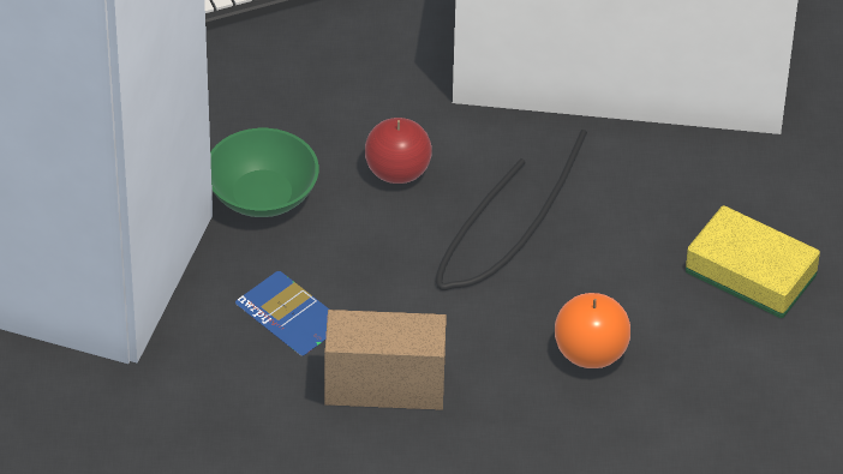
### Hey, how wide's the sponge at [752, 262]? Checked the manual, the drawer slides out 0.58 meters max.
About 0.07 meters.

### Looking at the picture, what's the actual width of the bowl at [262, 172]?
About 0.09 meters.

